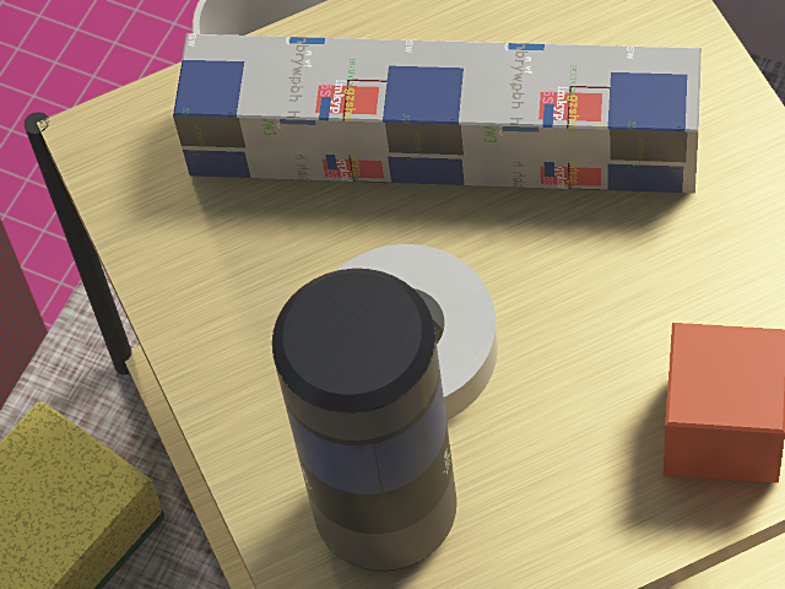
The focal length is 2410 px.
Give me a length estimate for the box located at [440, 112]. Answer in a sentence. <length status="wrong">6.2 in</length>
It's 7.9 in long.
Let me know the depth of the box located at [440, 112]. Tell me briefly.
Depth: 36.4 in.
